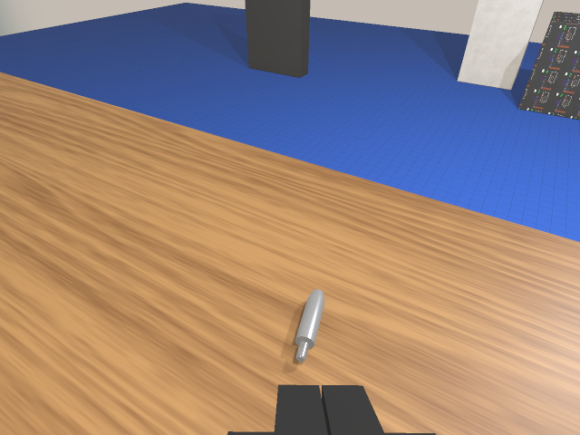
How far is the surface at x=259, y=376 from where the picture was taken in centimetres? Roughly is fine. 20 cm
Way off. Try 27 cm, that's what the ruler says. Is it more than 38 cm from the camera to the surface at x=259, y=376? no
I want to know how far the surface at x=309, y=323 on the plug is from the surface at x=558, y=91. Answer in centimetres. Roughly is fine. 341 cm
